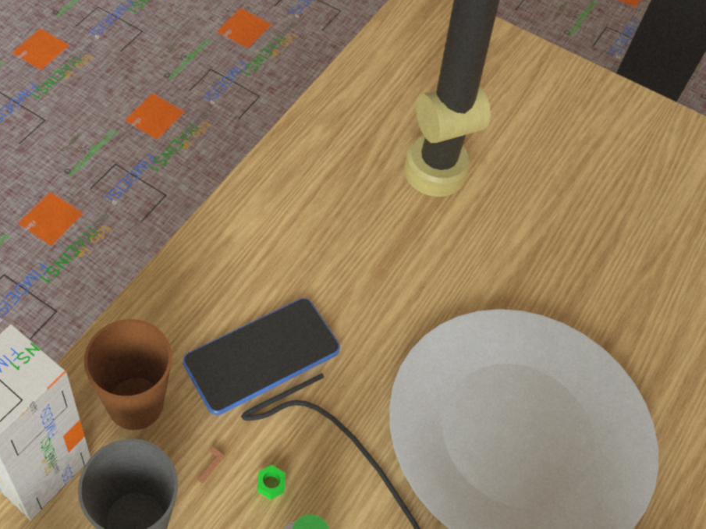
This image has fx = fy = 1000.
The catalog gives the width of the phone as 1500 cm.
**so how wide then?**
That 1500 cm doesn't fit this picture. I'd estimate 7.3 cm.

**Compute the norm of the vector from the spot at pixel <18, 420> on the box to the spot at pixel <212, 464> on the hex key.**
~24.4 cm

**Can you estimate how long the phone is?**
~15.2 cm

